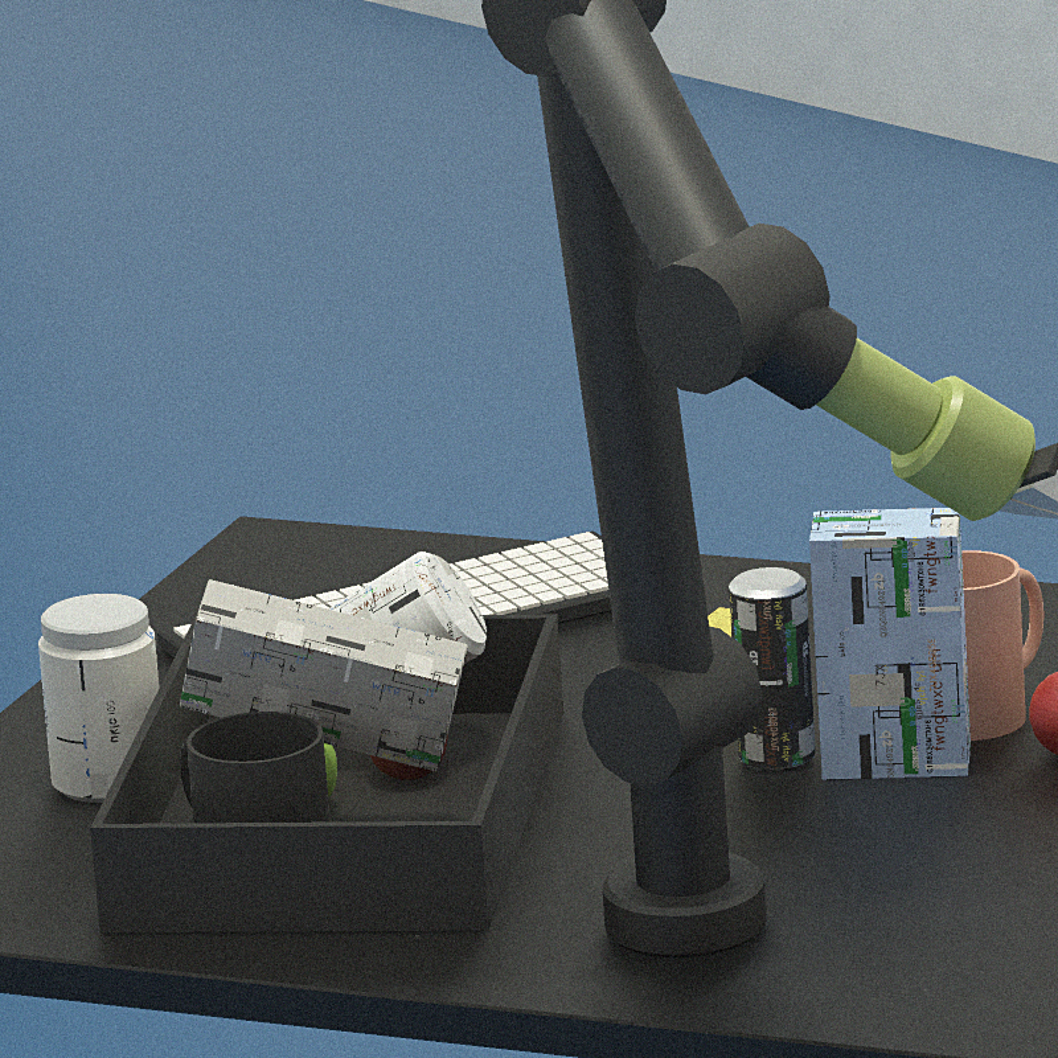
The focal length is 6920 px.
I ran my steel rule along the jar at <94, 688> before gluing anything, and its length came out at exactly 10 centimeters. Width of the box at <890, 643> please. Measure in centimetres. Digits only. 8
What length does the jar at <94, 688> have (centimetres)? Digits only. 10
